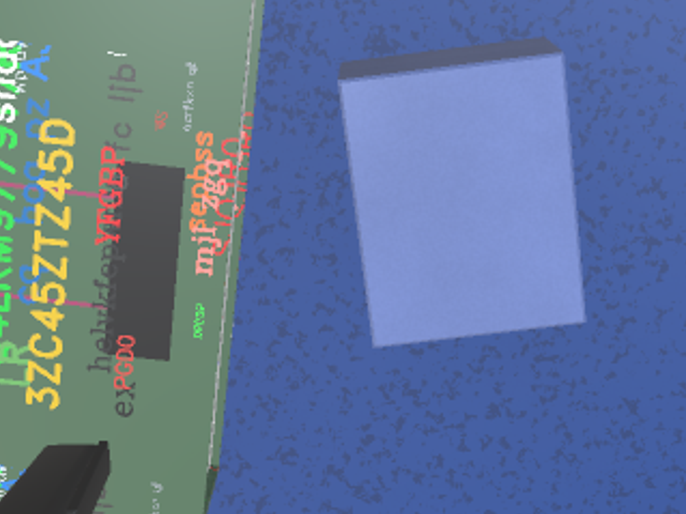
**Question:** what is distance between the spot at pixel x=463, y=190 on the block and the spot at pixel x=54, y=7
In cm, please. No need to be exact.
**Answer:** 9cm

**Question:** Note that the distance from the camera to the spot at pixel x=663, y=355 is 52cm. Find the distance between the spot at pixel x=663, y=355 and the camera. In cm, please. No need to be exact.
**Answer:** 52cm

